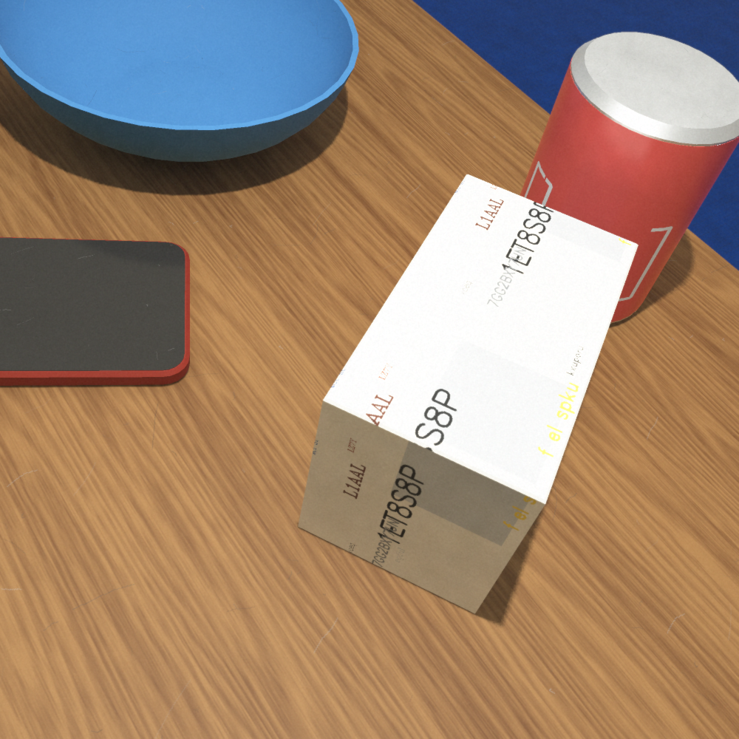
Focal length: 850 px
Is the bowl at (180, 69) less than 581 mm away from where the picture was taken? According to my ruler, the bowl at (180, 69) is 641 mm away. nope
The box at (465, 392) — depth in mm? 354 mm
